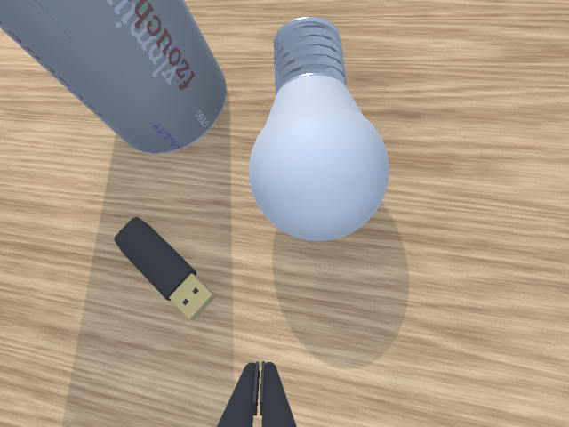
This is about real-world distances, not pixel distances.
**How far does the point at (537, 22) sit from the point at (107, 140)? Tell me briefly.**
Just about 18.7cm.

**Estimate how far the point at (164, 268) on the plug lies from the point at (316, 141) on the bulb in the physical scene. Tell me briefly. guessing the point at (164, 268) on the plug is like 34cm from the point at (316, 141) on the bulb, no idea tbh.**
About 7.8cm apart.

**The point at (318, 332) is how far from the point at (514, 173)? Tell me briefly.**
Looks like 8.9cm.

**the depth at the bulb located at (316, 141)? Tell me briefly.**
The depth is 12.8cm.

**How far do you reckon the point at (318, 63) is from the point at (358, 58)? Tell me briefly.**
4.3cm or so.

